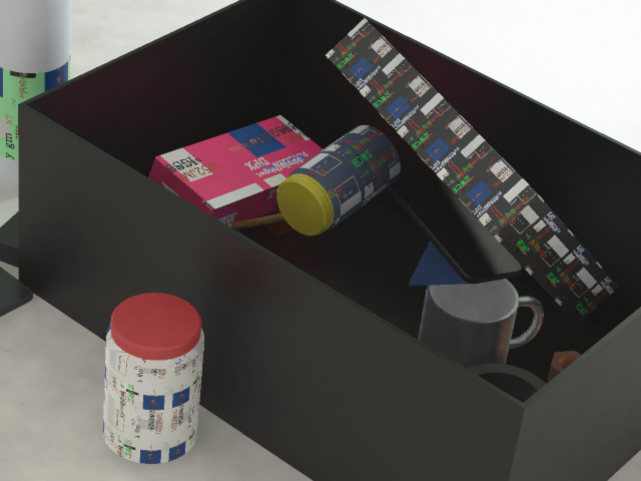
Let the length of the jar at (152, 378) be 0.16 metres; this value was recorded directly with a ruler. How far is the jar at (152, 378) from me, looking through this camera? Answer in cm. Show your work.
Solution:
Real size = 16.0 cm (as stated)
Edge pixels: (149, 463), (157, 292)
Size in pixels = sqrt((157 - 149)^2 + (463 - 292)^2) = 171 px
Focal length ≈ 1780 px
Depth = focal length * real size / size in pixels = 1780 * 16.0 / 171 = 166.5 cm
